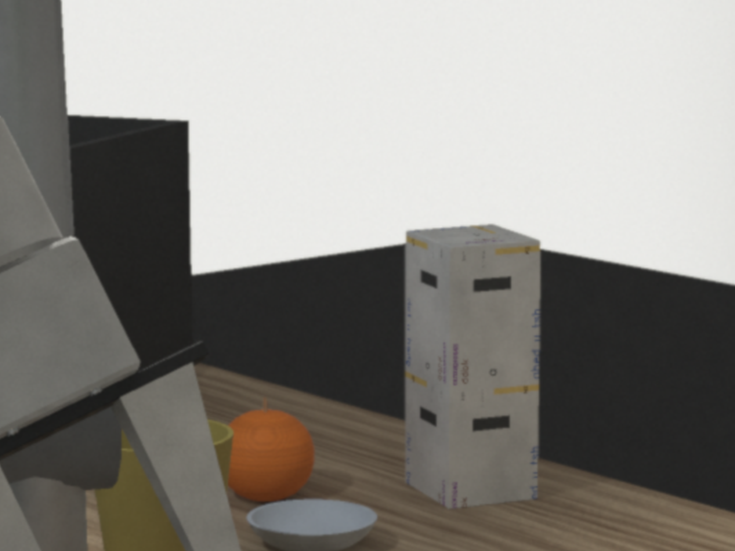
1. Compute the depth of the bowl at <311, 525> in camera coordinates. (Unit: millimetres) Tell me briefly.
Somewhere near 1666mm.
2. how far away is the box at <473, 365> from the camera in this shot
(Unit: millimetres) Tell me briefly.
That's 1714mm.
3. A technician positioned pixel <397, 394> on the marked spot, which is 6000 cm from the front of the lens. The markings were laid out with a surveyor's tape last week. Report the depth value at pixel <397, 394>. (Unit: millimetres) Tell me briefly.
Roughly 6003mm. The 6000 cm figure must have the wrong number or unit.
